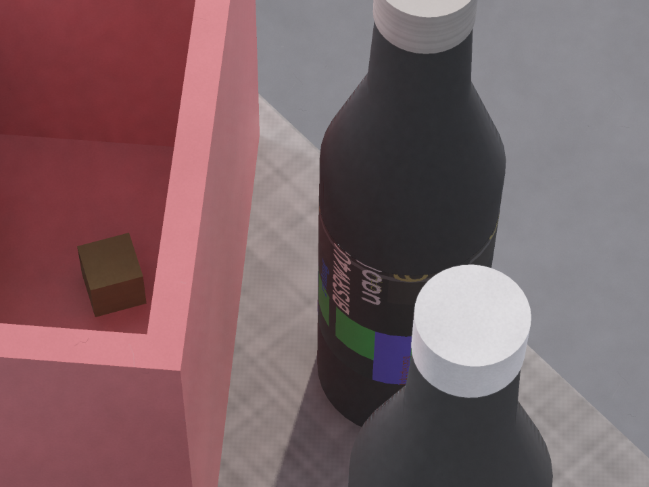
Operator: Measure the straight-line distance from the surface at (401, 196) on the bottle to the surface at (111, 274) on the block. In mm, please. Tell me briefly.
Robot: Somewhere around 172 mm.
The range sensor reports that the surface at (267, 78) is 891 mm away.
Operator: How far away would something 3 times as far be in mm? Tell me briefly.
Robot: That comes to 2673 mm.
